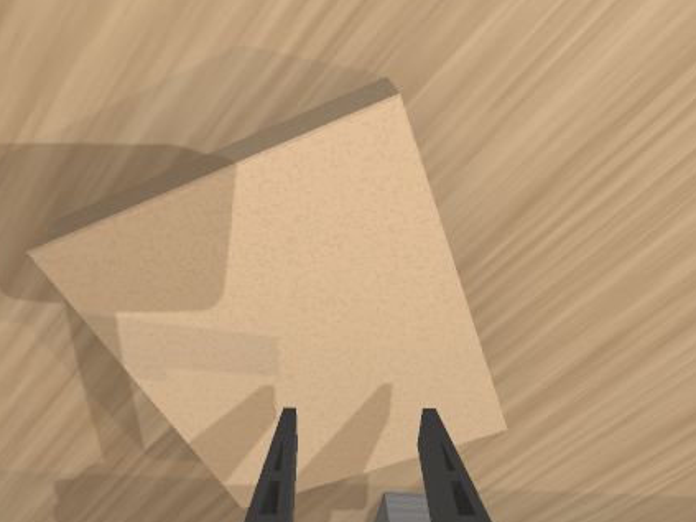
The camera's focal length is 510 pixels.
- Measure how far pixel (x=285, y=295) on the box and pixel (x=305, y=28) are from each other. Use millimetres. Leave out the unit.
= 76
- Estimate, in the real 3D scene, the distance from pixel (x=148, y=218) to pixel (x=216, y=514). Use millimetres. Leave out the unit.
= 173
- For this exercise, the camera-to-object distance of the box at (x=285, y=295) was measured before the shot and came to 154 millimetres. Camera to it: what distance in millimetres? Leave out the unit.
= 154
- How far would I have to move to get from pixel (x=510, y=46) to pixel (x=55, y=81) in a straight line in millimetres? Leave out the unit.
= 128
